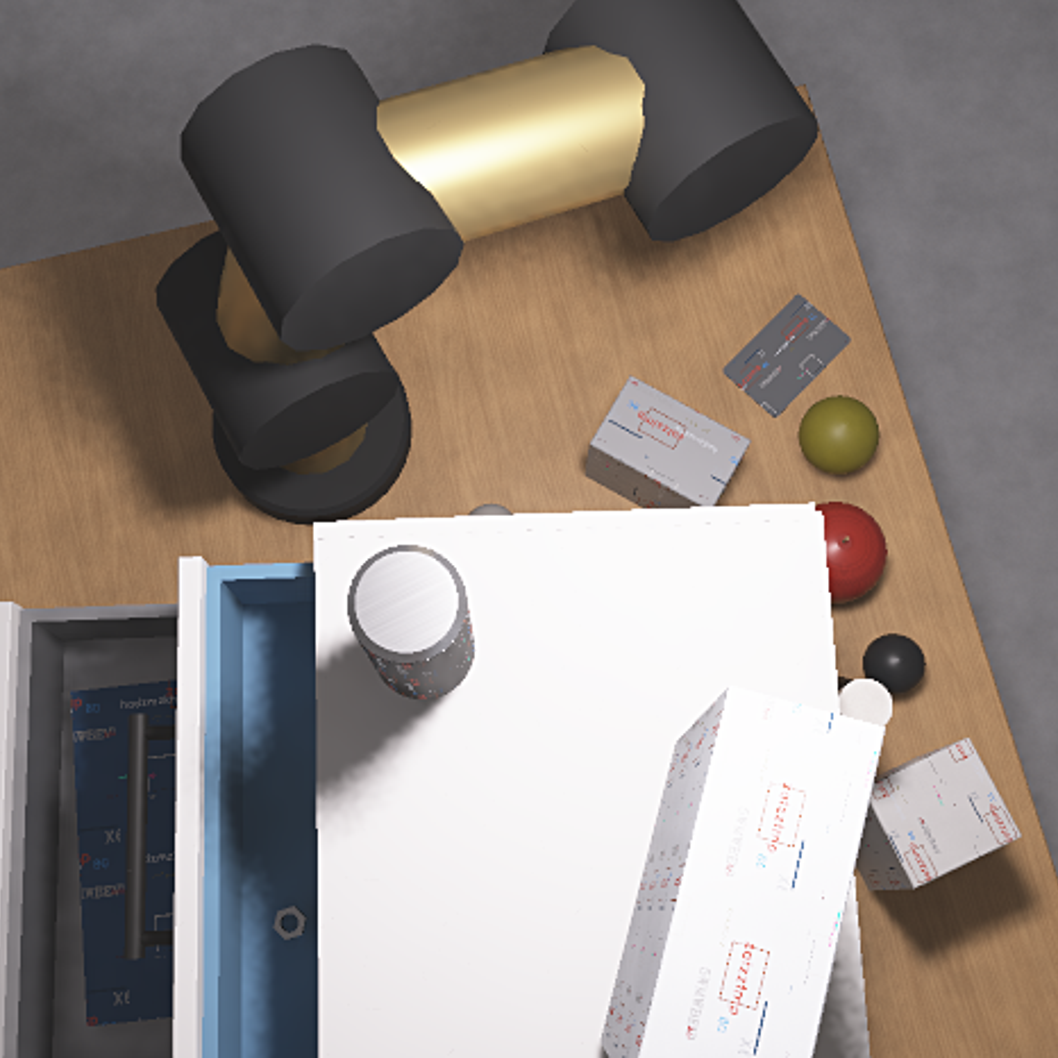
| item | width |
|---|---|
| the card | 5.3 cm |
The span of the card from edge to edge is 5.3 cm.
